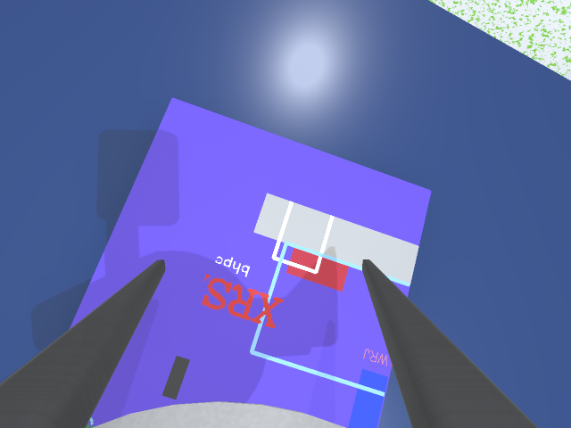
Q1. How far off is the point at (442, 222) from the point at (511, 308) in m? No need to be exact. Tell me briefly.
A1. About 0.06 meters.

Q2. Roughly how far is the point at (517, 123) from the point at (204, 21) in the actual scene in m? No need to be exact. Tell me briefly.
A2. approx 0.2 meters

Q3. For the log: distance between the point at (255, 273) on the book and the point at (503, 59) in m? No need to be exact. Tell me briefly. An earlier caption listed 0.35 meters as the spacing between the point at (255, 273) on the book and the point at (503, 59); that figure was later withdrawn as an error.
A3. Estimated: 0.21 meters.

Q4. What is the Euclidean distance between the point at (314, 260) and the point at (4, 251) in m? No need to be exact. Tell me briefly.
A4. Approximately 0.15 meters.

